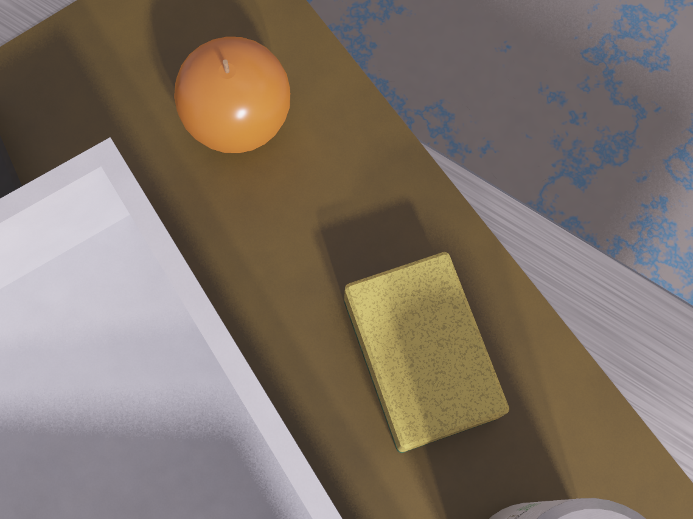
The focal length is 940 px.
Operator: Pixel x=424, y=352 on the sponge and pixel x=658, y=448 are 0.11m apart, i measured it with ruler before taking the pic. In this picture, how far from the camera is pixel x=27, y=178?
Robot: The depth is 0.425m.
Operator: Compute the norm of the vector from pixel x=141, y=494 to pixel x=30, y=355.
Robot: Straight line: 0.077m.
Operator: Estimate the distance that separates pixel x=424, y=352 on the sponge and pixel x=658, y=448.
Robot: It comes to 0.11m.
